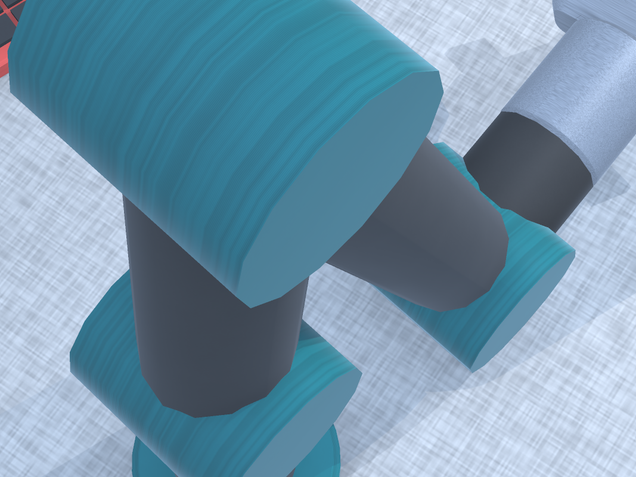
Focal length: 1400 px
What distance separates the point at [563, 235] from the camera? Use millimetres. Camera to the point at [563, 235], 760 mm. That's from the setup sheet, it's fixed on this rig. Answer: 760 mm from the camera.
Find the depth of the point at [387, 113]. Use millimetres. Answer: Depth: 343 mm.
